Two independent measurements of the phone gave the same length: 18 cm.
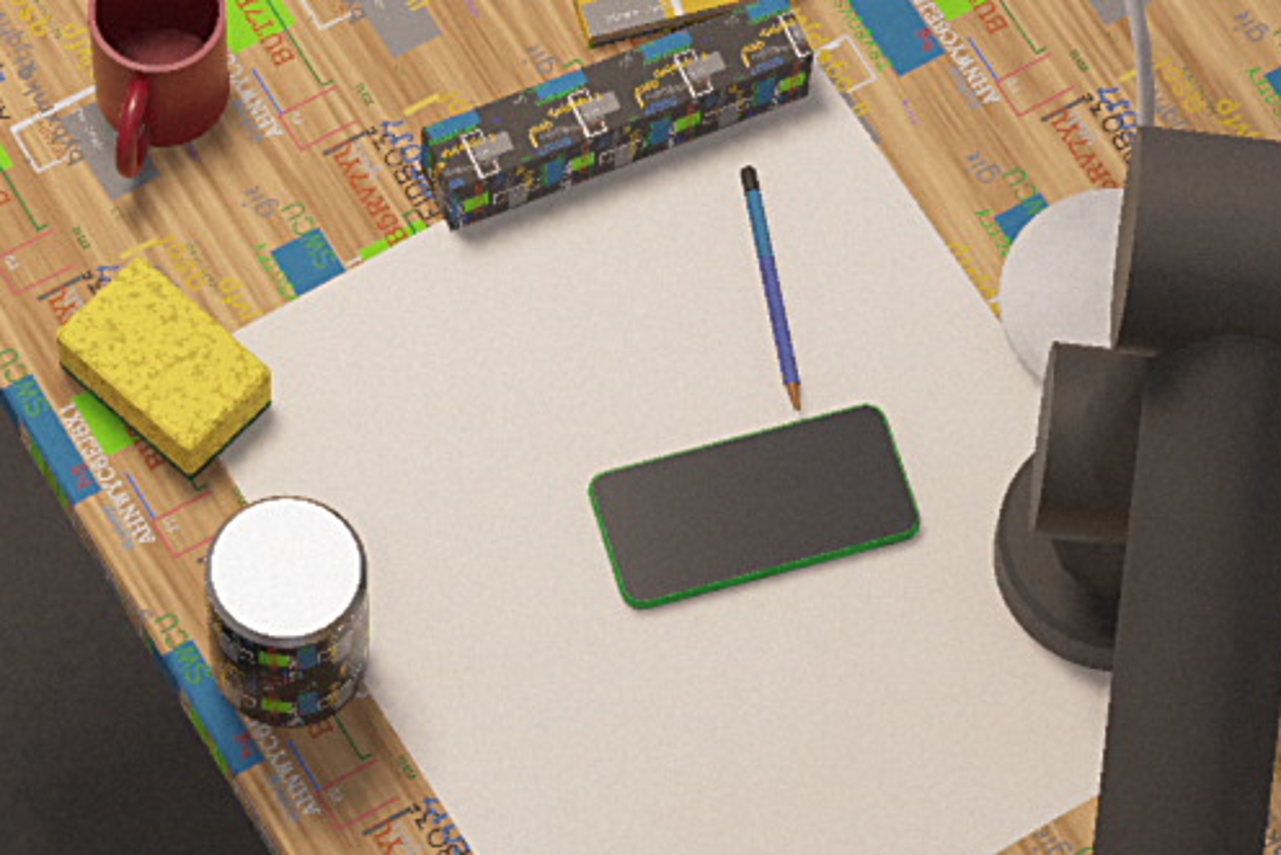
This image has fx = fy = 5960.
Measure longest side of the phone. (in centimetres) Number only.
18
